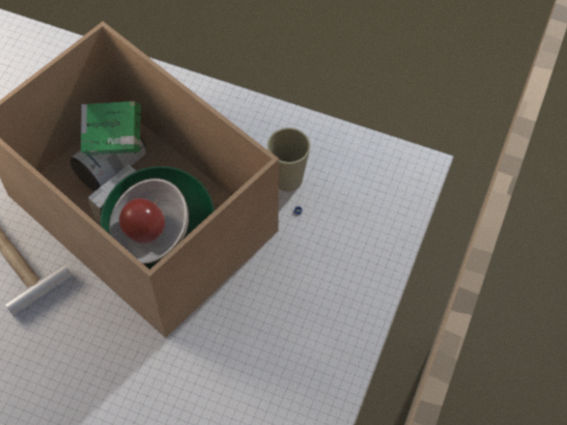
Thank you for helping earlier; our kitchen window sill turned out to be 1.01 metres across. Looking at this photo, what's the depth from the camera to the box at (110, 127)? 1.6 metres
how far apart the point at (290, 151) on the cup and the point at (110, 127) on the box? 0.3 metres
